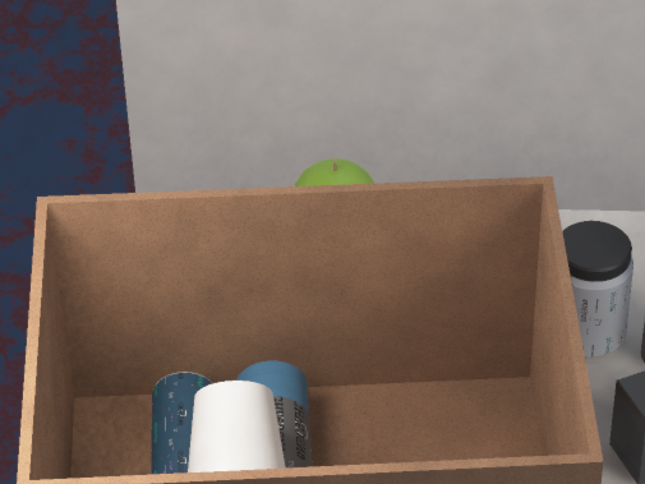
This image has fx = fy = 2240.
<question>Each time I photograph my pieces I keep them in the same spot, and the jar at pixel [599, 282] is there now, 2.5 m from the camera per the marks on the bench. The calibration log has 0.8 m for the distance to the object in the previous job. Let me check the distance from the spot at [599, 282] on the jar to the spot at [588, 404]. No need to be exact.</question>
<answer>0.4 m.</answer>
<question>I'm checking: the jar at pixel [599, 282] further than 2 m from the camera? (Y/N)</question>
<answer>Y.</answer>
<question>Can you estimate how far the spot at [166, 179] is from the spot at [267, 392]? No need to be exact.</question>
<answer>1.1 m.</answer>
